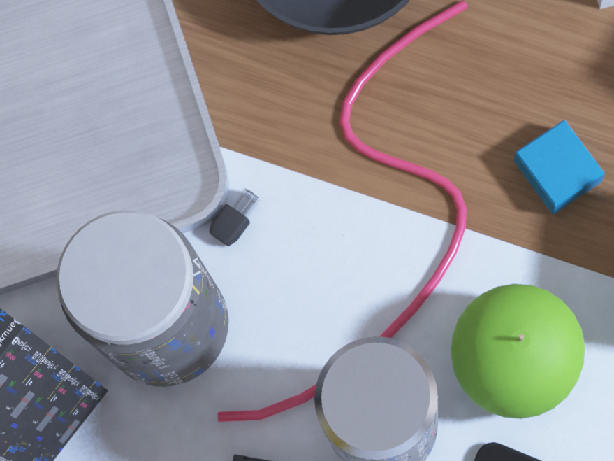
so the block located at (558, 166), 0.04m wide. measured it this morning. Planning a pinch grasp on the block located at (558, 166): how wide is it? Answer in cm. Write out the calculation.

Physical size ≈ 4.0 cm (your figure)
Answer: 4.0 cm
